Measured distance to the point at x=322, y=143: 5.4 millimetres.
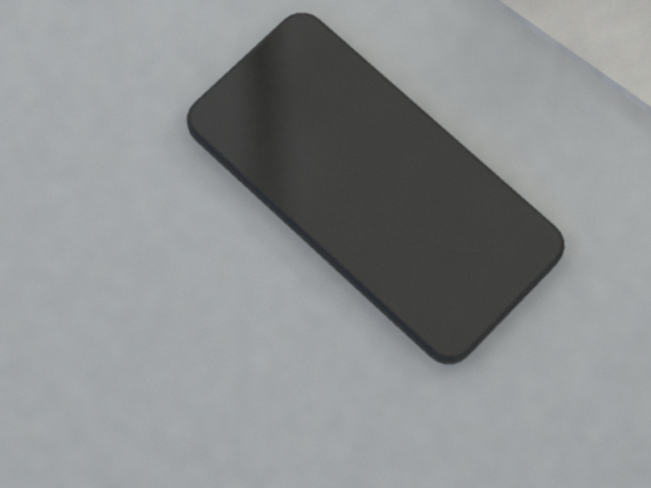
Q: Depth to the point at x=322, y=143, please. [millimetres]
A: Roughly 651 millimetres. The 5.4 millimetres figure must have the wrong number or unit.
